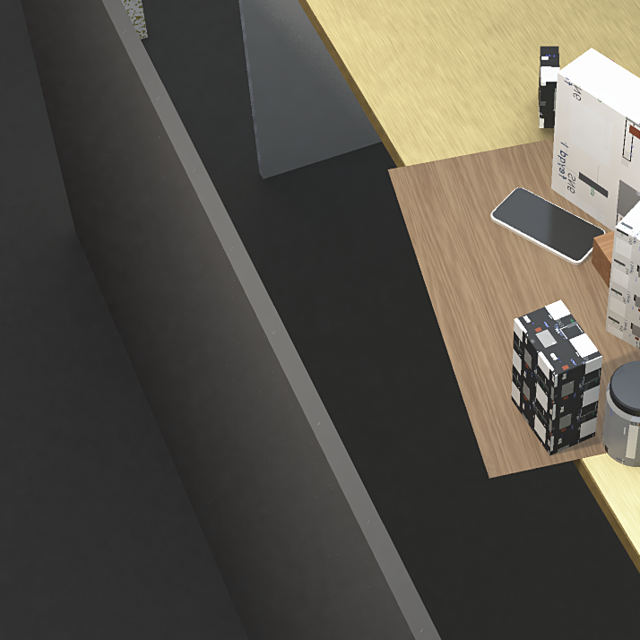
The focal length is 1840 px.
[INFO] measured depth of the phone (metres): 2.46
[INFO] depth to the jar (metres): 2.13
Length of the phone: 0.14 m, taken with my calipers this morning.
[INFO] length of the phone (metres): 0.14
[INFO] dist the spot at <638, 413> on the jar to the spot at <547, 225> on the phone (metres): 0.4
